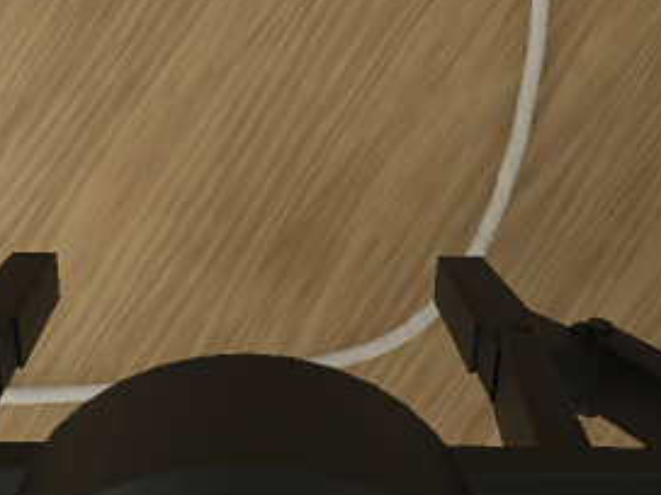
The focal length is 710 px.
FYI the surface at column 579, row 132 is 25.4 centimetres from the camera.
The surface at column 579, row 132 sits 25.4 centimetres from the camera.
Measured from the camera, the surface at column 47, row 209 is 22.3 centimetres away.
